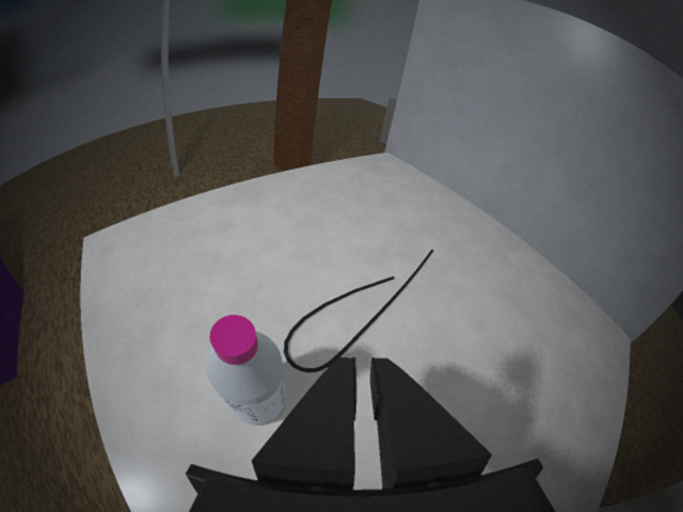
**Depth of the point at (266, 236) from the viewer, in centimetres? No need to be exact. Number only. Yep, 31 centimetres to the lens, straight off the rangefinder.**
31

